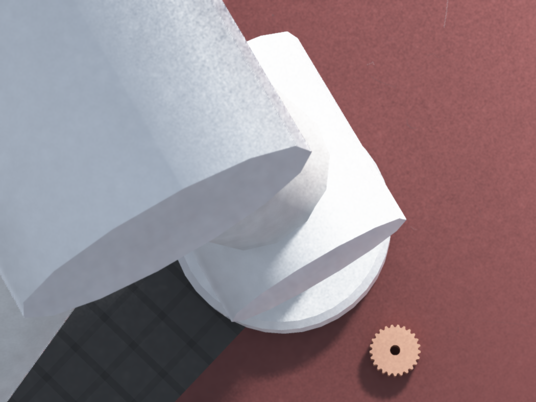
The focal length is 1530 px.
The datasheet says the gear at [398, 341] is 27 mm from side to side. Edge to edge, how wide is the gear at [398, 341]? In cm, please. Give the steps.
True span ≈ 2.7 cm (your figure)
No estimate is needed, so the answer is 2.7 cm.
